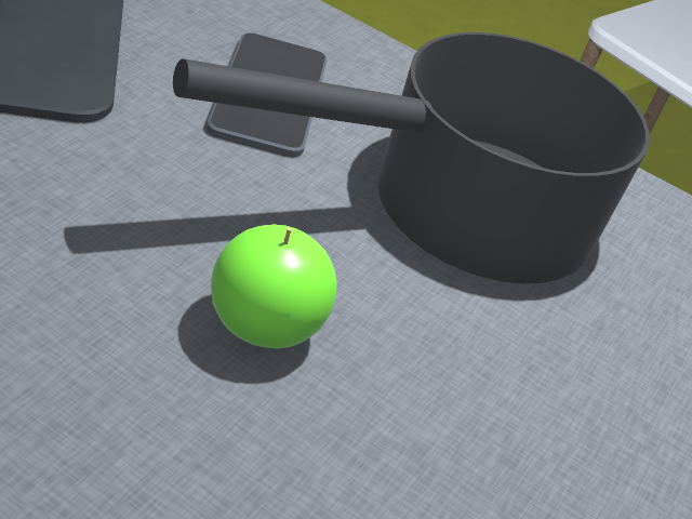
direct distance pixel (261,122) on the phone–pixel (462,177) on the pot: 0.176 m.
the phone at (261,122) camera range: 0.793 m.
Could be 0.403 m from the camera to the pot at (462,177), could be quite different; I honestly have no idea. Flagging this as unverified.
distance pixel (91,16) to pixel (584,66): 0.379 m.
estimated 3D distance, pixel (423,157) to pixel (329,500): 0.249 m.
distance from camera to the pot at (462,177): 0.693 m.
